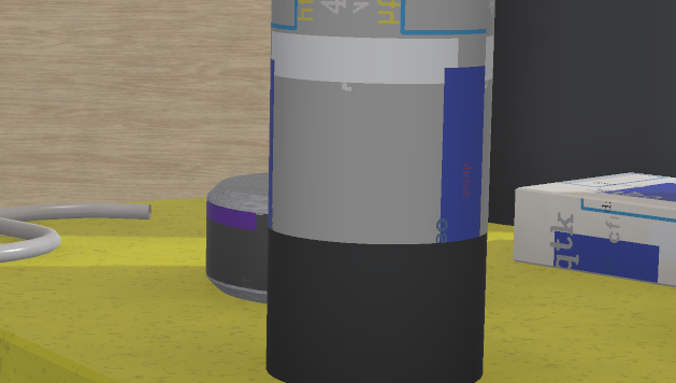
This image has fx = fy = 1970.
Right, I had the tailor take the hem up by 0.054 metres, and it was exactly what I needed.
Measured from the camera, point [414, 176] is 0.509 metres away.
